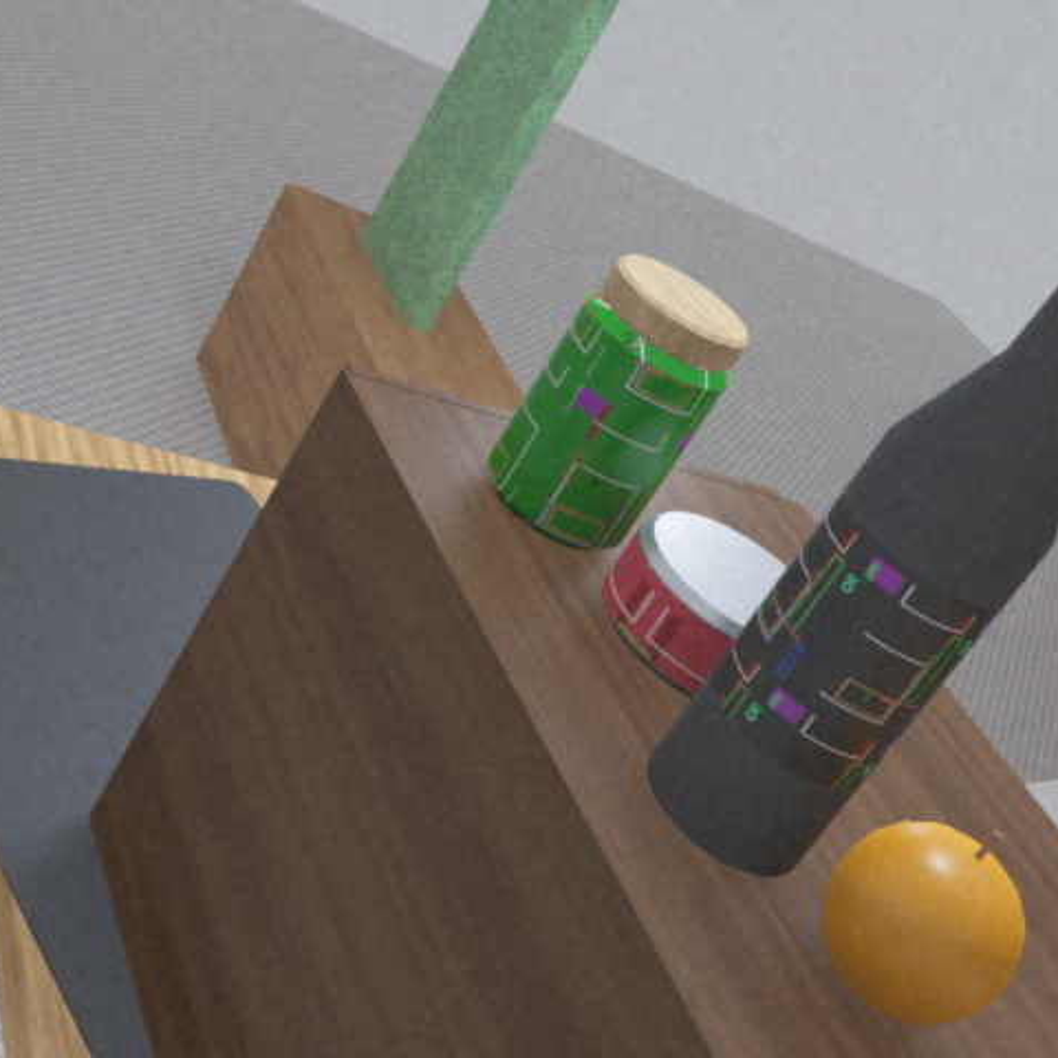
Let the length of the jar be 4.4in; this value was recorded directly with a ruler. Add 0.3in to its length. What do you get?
4.7in
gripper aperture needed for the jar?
2.4in
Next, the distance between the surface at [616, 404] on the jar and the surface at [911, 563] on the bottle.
6.6in
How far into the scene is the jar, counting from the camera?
24in
